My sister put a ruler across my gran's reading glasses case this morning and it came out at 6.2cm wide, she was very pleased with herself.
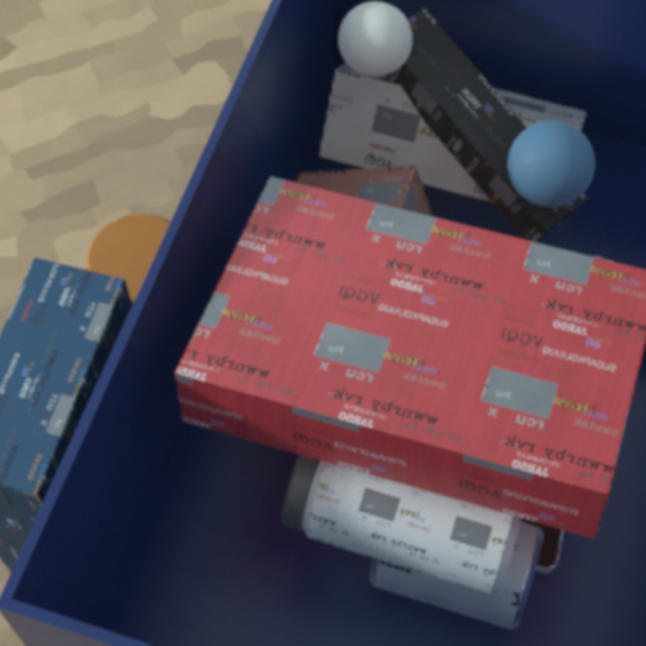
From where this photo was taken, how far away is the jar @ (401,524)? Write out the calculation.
Real span ≈ 5.3 cm
Endpoints: (387, 562), (409, 486)
Span in pixels = √((409 - 387)² + (562 - 486)²) = 79 px
Focal length ≈ 1420 px
Depth = focal length · real span / span in pixels = 1420 · 5.3 / 79 = 95.3 cm
